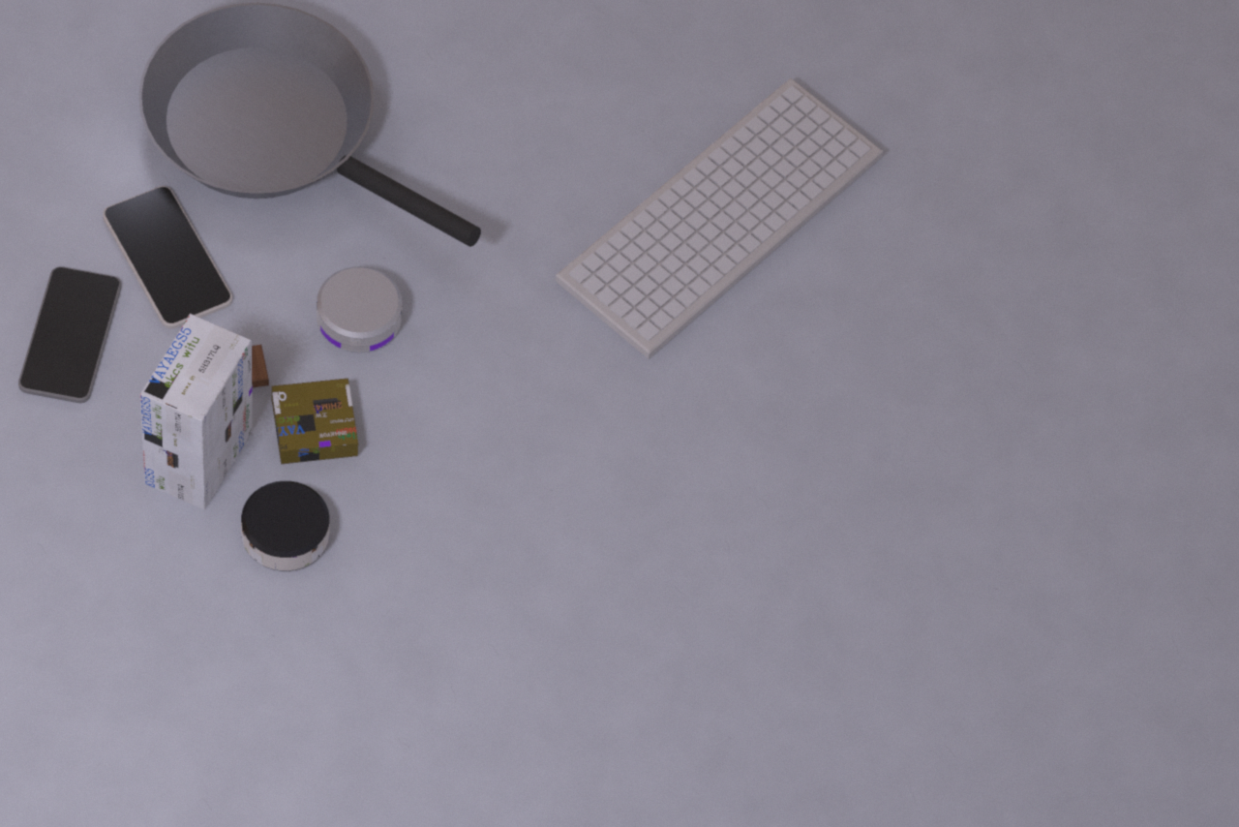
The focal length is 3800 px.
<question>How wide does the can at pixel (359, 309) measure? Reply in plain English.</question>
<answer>The span of the can at pixel (359, 309) from edge to edge is 0.08 metres.</answer>
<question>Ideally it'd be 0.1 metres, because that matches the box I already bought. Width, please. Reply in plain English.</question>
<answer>The span of the can at pixel (359, 309) from edge to edge is 0.08 metres.</answer>
